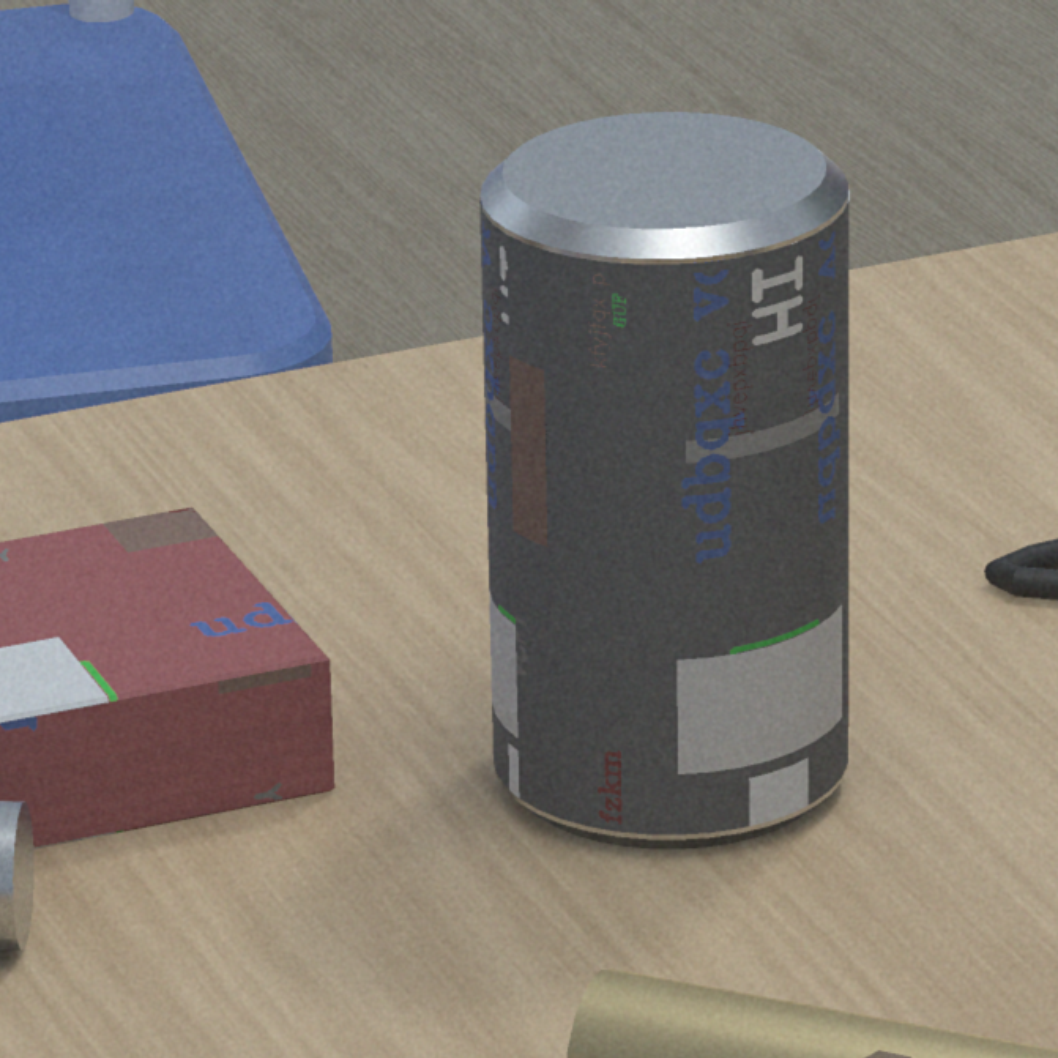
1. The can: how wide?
about 65 mm
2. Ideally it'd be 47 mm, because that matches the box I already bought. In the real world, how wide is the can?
about 65 mm
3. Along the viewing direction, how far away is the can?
about 1172 mm
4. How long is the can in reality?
about 134 mm
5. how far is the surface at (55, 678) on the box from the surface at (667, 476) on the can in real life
about 125 mm
